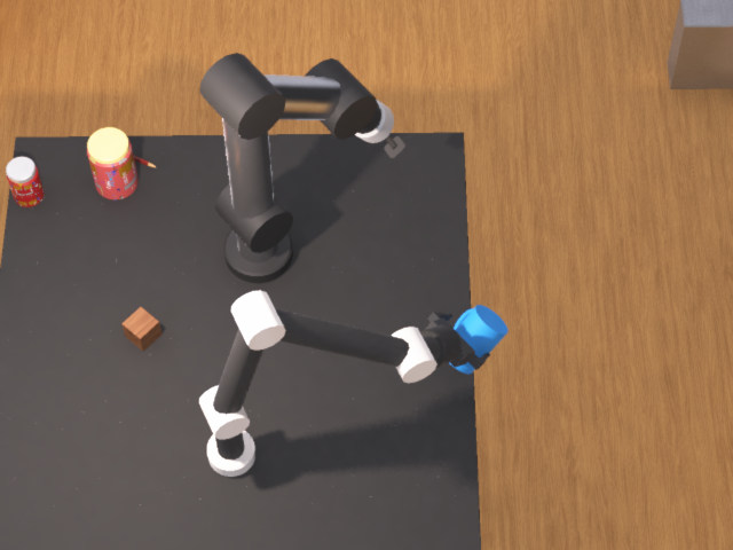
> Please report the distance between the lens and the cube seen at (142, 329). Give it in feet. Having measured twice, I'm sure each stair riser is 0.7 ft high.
11.3 ft
